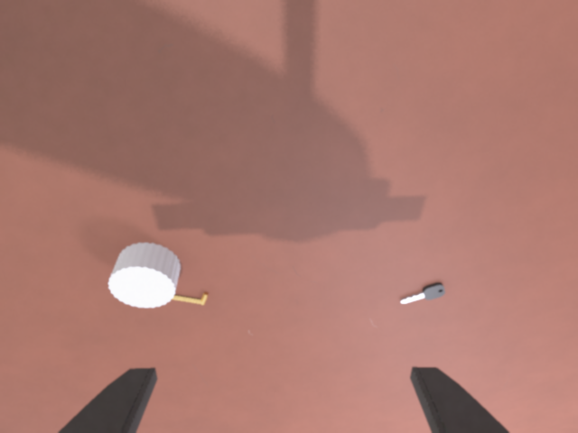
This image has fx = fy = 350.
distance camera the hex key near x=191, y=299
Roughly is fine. 29 centimeters
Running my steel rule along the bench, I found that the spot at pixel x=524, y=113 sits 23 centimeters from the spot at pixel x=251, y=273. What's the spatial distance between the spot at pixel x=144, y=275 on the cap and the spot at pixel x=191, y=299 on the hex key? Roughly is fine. 7 centimeters
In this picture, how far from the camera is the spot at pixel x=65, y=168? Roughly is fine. 22 centimeters
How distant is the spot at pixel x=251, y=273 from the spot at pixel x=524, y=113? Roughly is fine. 23 centimeters
